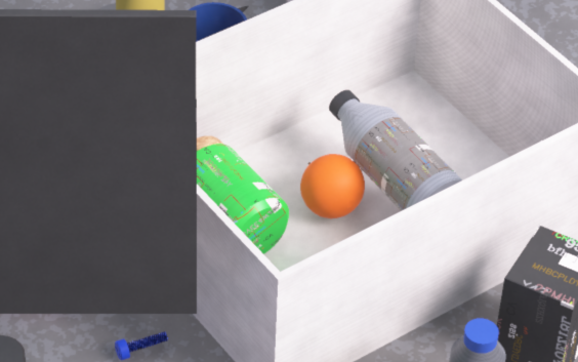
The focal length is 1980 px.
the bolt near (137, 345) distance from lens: 1.9 m
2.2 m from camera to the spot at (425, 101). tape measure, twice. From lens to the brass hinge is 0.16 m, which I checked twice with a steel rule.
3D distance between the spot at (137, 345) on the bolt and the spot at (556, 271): 0.4 m
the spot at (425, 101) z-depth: 2.2 m
